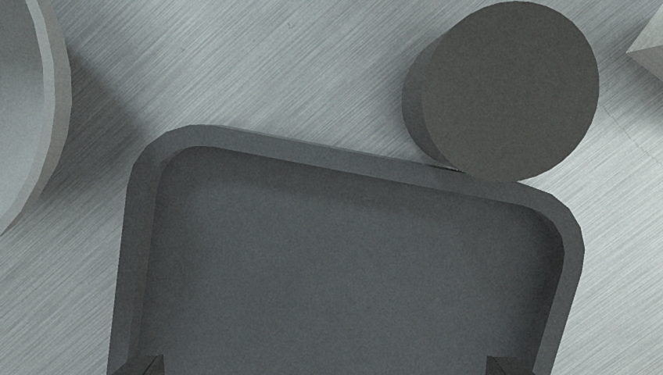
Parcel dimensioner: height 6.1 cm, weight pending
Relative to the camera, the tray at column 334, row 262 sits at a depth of 16 cm.
